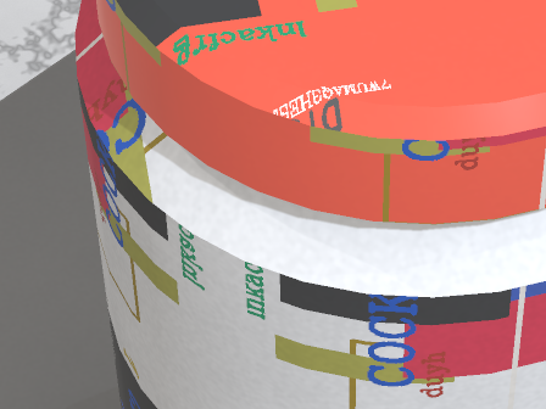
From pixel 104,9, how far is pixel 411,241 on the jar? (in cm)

The 3D distance between pixel 411,241 on the jar and pixel 104,9 comes to 3.6 cm.

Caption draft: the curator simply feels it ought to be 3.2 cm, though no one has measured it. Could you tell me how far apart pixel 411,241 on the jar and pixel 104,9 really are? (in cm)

Measured in 3D, the distance from pixel 411,241 on the jar to pixel 104,9 is 3.6 cm.

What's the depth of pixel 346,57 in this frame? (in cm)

The distance from the camera to pixel 346,57 is 19.2 cm.

